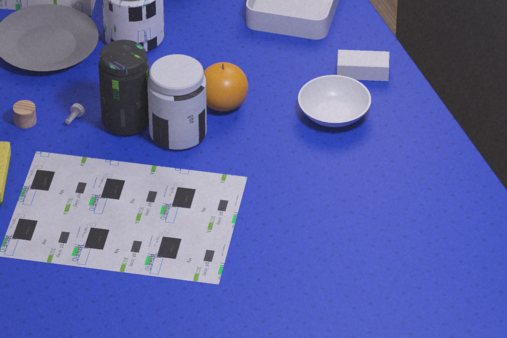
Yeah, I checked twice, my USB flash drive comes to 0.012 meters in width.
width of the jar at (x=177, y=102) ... 0.08 meters
